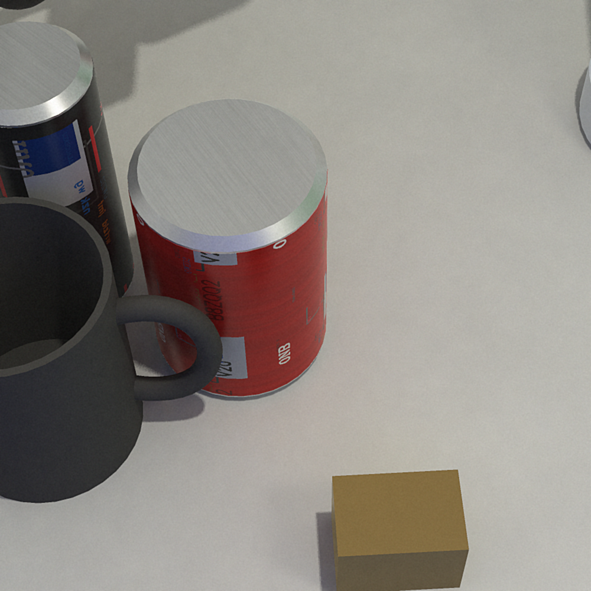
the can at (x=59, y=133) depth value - 45.8 cm
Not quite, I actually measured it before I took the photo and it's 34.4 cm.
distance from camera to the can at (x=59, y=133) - 34.4 cm
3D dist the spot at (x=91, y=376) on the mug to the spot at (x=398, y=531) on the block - 9.4 cm
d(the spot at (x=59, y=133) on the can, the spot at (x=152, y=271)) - 4.7 cm
